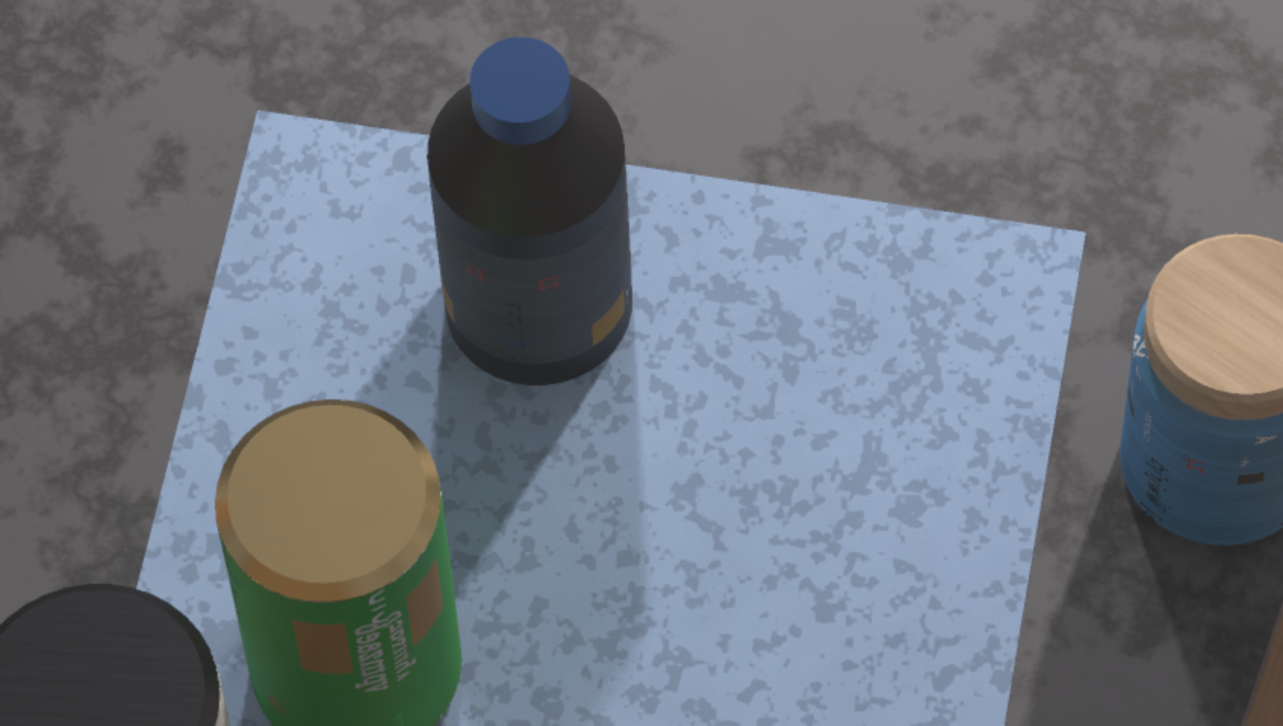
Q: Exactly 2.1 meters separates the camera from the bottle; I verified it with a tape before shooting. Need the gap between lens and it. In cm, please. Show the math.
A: Distance from the camera = 210.0 cm, as given
There's nothing to calculate: the depth is 210.0 cm.
